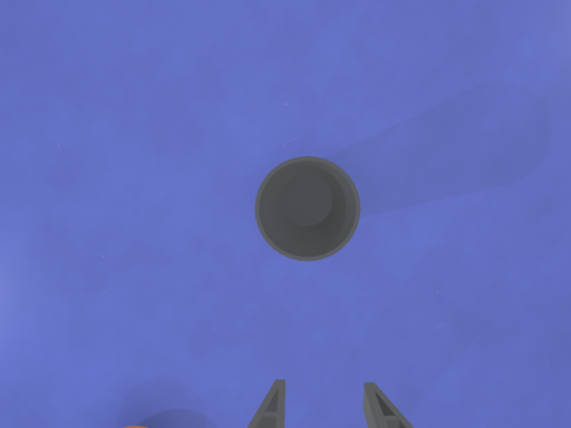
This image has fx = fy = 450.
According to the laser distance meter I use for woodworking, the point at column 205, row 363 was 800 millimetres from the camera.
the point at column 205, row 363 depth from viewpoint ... 800 millimetres.
